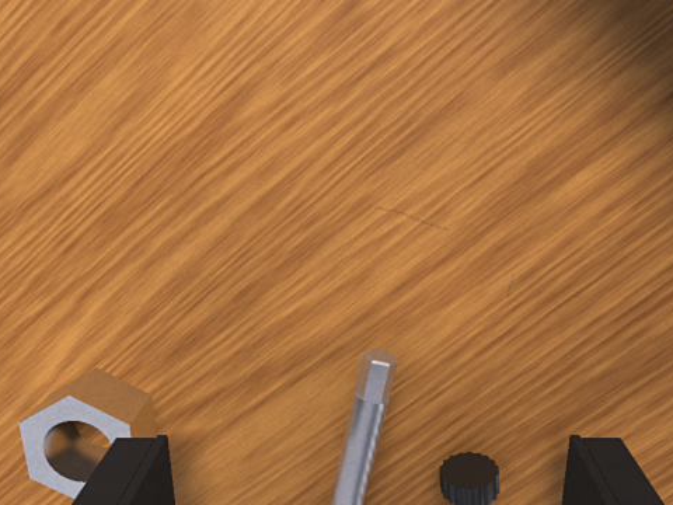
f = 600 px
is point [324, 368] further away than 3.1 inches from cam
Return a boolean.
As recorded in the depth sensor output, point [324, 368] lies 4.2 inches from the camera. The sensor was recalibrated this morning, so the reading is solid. true
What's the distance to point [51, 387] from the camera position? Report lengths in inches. approximately 4.4 inches
